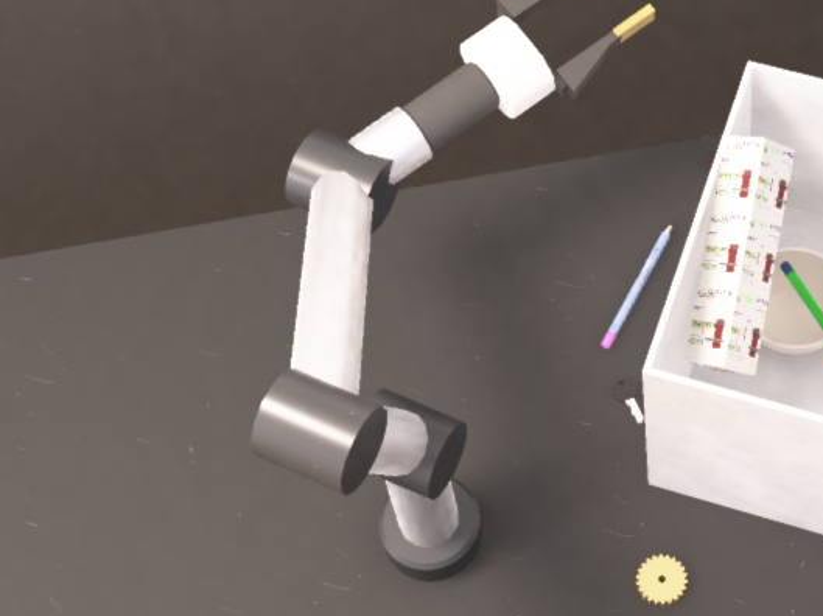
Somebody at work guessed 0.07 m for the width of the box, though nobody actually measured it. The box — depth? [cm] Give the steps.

Physical size ≈ 5.6 cm
Endpoints: (706, 248), (774, 260)
Size in pixels = sqrt((774 - 706)^2 + (260 - 248)^2) = 69 px
Focal length ≈ 2160 px
Depth = focal length * physical size / size in pixels = 2160 * 5.6 / 69 = 175.3 cm
